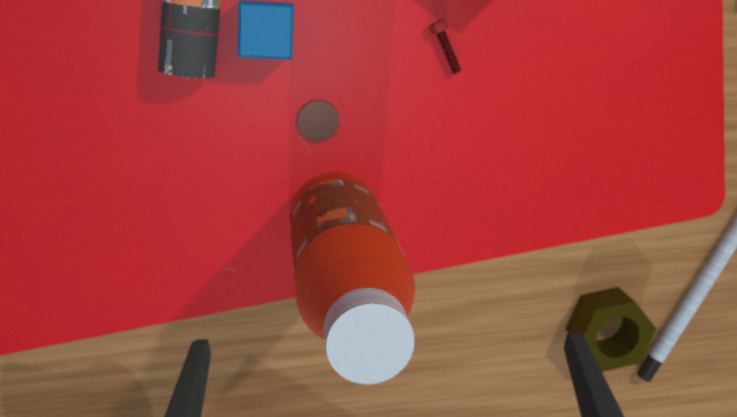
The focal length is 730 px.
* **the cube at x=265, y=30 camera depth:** 32 cm
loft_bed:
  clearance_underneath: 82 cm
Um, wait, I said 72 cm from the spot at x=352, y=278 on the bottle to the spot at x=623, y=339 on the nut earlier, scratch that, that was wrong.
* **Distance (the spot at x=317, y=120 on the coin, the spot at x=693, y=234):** 22 cm
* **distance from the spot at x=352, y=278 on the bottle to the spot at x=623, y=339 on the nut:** 22 cm
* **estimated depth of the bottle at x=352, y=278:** 26 cm
